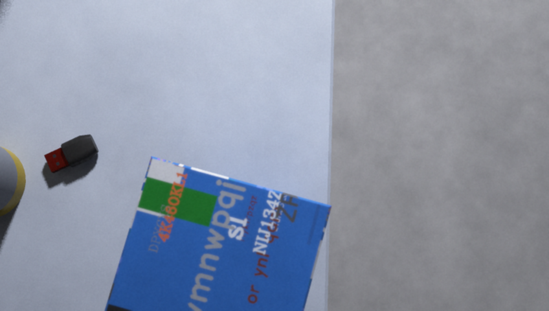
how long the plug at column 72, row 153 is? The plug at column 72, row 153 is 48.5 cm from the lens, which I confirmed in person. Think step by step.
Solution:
Distance from the camera ≈ 48.5 cm, as given
Edge pixels: (47, 164), (94, 142)
Size in pixels = sqrt((94 - 47)^2 + (164 - 142)^2) = 52 px
Focal length ≈ 730 px
Real size = distance from the camera * size in pixels / focal length = 48.5 * 52 / 730 = 3.5 cm
